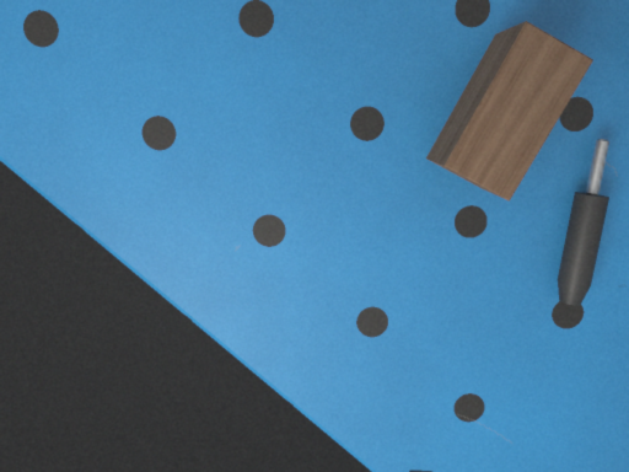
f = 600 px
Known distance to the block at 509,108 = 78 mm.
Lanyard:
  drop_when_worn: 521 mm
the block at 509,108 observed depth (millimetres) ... 78
